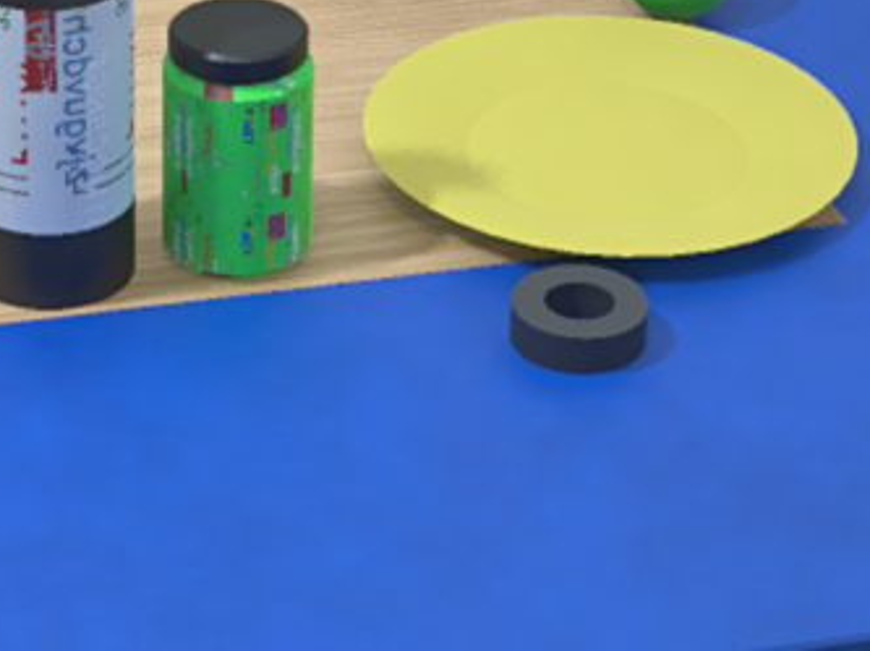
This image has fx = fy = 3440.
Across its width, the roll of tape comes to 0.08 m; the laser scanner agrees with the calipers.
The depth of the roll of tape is 2.02 m.
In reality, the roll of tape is 0.08 m wide.
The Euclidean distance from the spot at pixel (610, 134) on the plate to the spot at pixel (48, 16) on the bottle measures 0.46 m.
